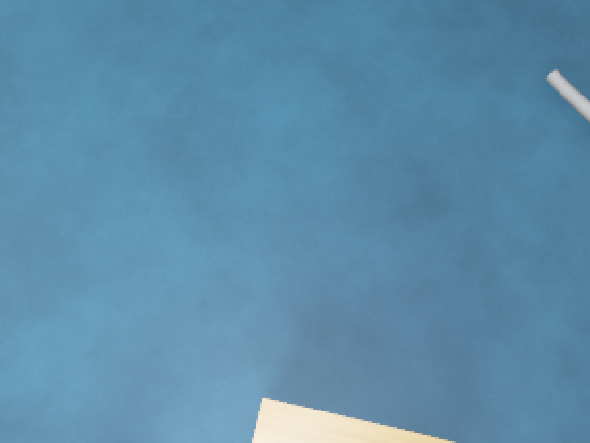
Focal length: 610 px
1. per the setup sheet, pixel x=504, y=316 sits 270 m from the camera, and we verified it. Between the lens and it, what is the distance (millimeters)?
Roughly 273 millimeters. The 270 m figure must have the wrong number or unit.
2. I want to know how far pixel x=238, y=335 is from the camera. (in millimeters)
~262 millimeters
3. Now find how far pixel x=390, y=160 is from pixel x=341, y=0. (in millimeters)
~97 millimeters
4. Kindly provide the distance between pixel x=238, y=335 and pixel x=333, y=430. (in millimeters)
~69 millimeters
